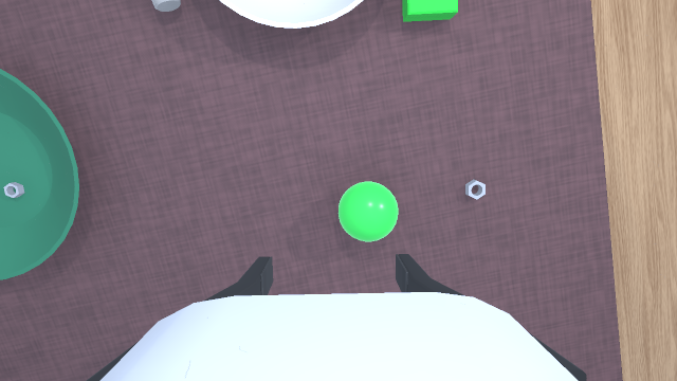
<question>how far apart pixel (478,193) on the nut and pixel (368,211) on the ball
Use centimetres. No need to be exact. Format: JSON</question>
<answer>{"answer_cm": 10}</answer>
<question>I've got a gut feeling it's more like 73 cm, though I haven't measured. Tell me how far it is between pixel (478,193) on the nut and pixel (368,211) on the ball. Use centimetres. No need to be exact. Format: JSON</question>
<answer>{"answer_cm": 10}</answer>
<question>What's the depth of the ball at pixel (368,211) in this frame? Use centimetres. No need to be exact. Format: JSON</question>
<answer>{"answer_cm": 22}</answer>
